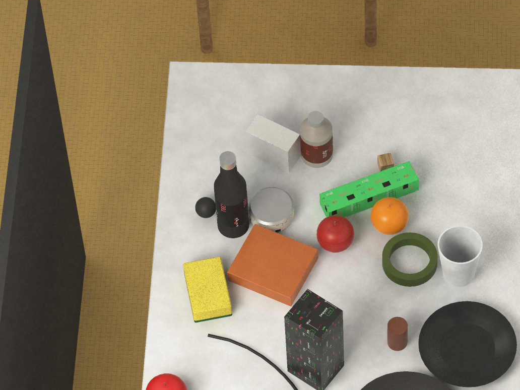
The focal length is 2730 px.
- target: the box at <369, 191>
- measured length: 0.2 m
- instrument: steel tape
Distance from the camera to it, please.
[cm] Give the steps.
True size = 20.0 cm (from the question)
Edges: (322, 209), (416, 174)
Apparent size = sqrt((416 - 322)^2 + (209 - 174)^2) = 100 px
Distance from the camera = focal length * true size / apparent size = 2730 * 20.0 / 100 = 546.0 cm
